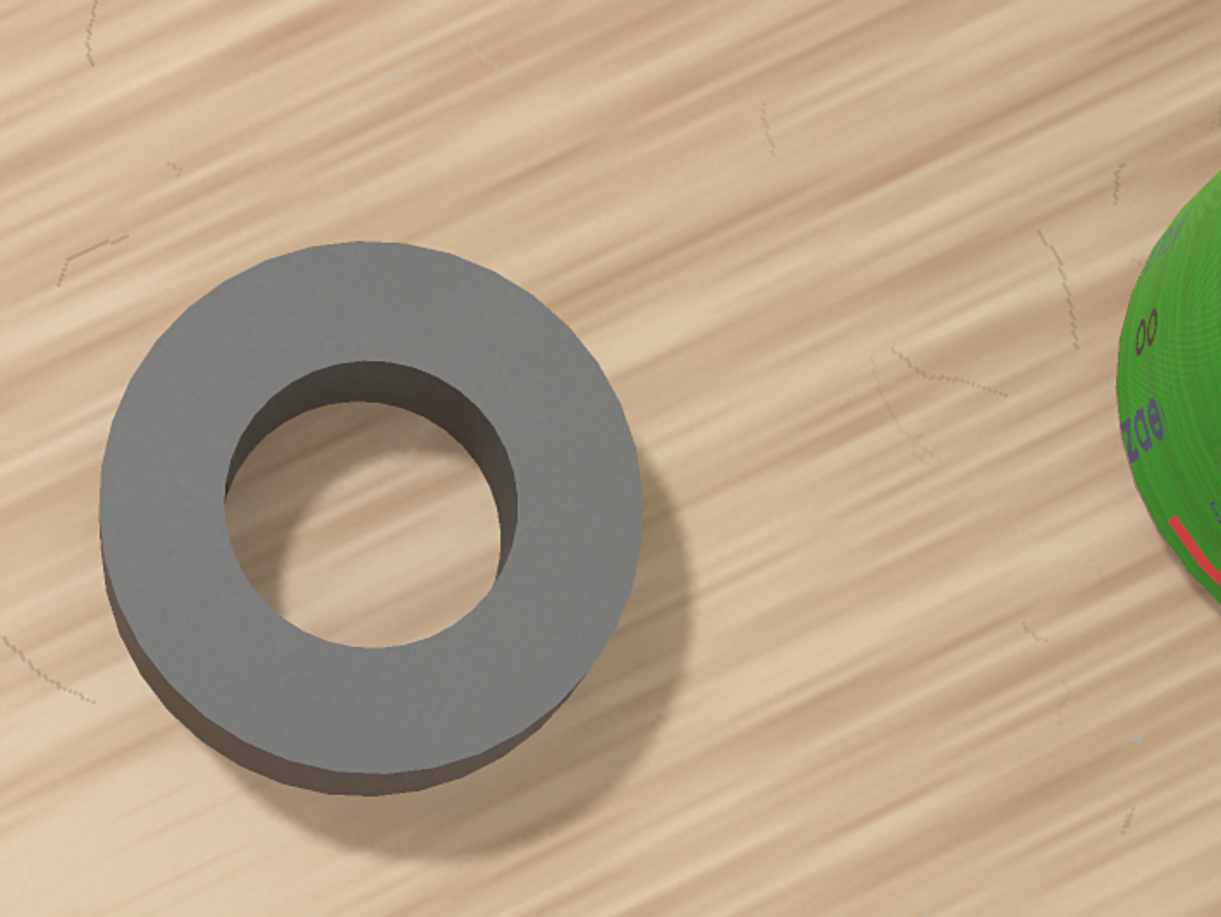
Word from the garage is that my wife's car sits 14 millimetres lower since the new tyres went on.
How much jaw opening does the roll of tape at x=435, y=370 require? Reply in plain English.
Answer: My estimate is 59 millimetres.
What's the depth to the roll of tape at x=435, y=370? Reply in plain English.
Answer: I'd estimate 391 millimetres.
